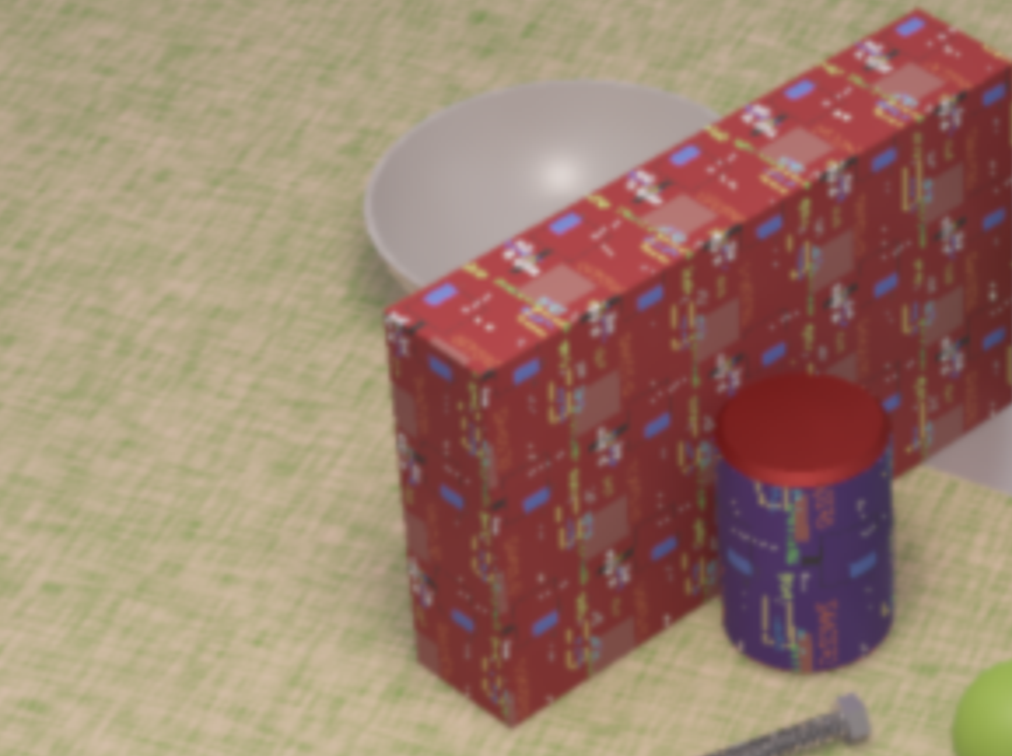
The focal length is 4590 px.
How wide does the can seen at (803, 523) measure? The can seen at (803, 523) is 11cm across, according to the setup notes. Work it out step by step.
Actual size = 11.0 cm (your figure)
Answer: 11.0 cm
